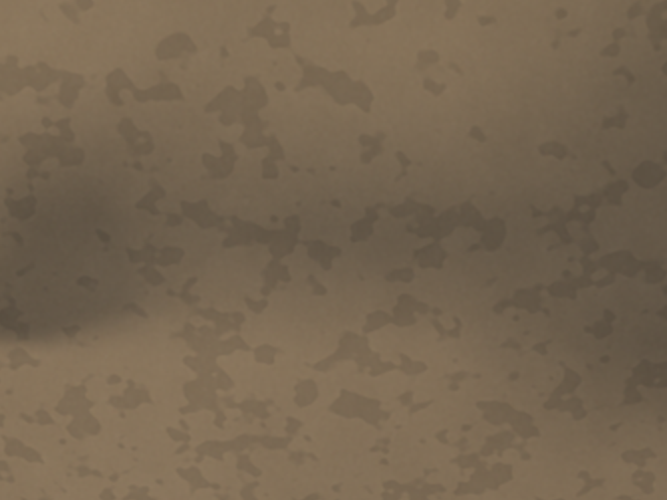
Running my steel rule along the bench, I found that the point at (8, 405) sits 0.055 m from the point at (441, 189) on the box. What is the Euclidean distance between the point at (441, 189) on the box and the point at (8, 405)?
0.055 m.

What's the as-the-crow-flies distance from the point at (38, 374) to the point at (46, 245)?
0.017 m.

